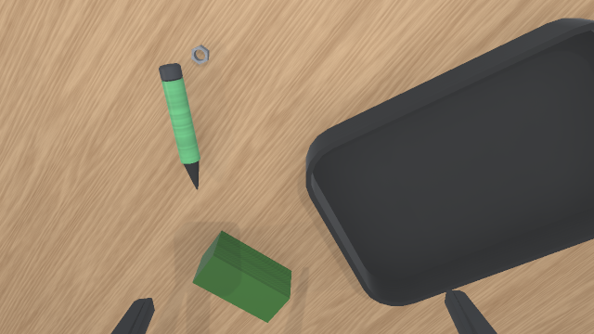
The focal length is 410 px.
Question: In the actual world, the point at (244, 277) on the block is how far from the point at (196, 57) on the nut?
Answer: ~0.15 meters

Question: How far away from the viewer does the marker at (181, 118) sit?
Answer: ~0.258 meters

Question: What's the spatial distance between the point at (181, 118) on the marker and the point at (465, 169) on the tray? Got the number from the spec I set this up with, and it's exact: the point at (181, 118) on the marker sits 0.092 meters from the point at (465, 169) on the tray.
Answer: 0.092 meters

